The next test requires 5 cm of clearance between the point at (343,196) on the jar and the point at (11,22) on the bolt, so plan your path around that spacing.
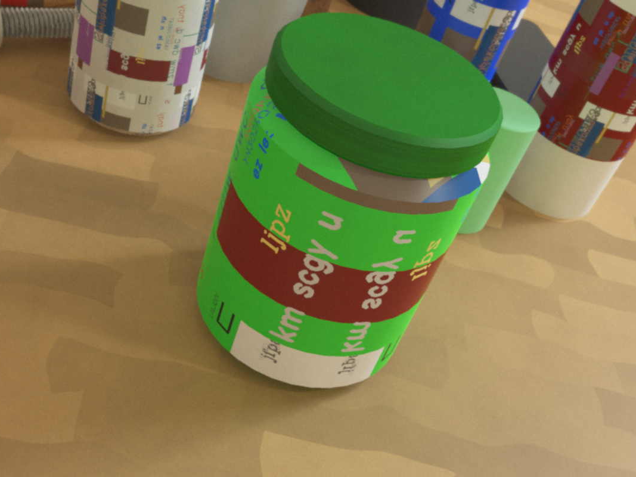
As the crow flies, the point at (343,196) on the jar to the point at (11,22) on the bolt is 25 cm.
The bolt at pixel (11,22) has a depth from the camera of 41 cm.
